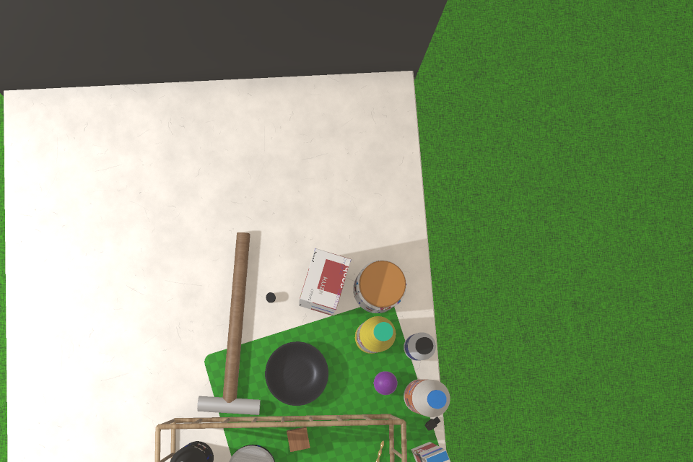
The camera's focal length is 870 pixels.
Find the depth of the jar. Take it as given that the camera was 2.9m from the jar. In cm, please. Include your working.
Distance from the camera ≈ 290.0 cm, as given
No estimate is needed, so the answer is 290.0 cm.
